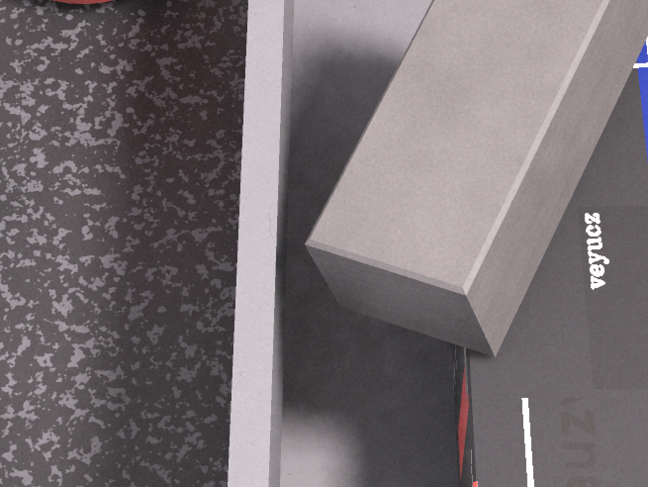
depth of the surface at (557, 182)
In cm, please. 56.9 cm.
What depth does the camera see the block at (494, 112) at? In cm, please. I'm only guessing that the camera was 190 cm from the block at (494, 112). 55.8 cm.
